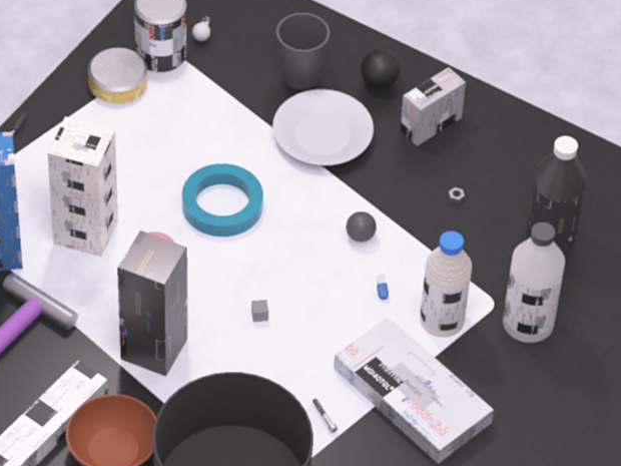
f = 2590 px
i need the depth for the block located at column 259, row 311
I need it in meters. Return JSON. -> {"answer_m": 3.46}
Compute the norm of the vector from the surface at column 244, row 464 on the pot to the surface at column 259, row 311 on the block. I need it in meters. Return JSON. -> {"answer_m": 0.24}
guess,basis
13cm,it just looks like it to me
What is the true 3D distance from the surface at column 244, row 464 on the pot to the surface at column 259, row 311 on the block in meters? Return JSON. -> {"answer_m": 0.24}
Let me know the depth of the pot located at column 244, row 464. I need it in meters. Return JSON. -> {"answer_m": 3.32}
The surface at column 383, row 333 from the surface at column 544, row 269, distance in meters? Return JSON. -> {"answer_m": 0.23}
